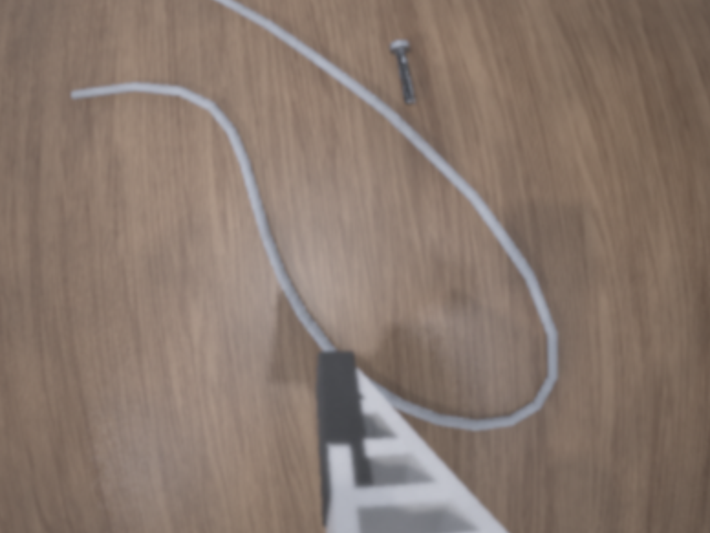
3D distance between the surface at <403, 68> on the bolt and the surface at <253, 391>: 189 millimetres
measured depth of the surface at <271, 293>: 245 millimetres
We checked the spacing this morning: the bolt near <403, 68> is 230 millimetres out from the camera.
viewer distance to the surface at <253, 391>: 245 millimetres
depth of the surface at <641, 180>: 225 millimetres
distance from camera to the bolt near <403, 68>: 230 millimetres
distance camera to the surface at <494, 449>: 232 millimetres
